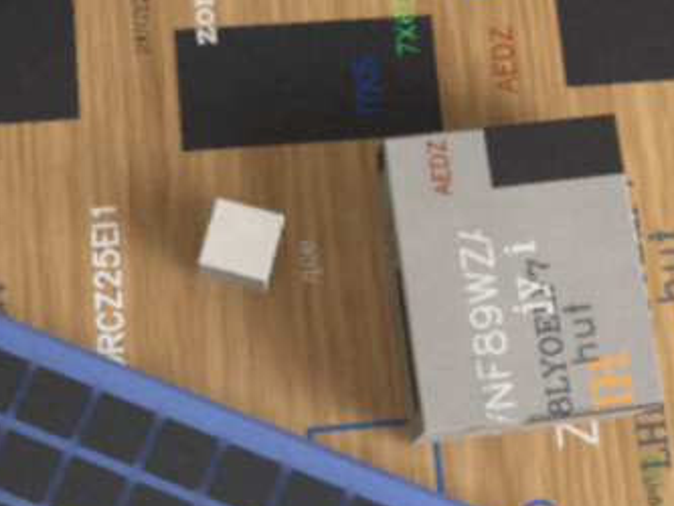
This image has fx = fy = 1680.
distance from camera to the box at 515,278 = 0.47 m
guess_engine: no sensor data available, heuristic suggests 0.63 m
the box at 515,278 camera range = 0.47 m
